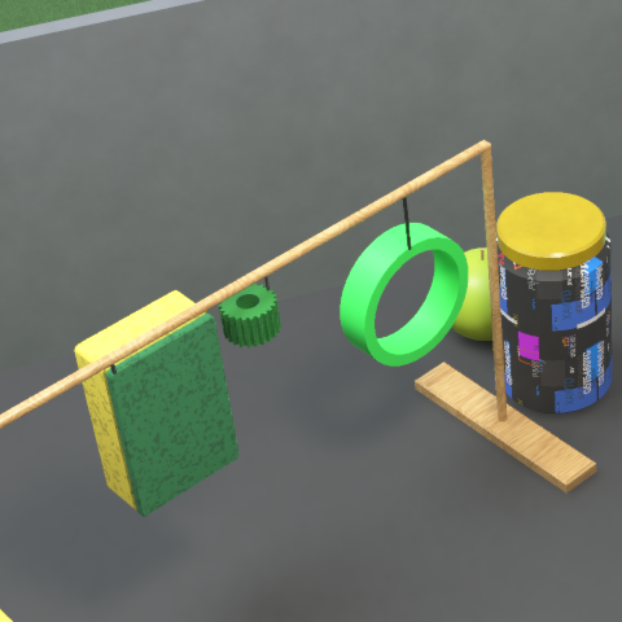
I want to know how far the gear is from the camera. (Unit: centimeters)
Maybe 106.8 centimetres.

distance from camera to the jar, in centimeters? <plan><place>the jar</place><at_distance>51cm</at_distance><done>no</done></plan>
The camera is 126.4 centimetres from the jar.

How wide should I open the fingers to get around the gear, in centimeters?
Maybe 3.3 centimetres.

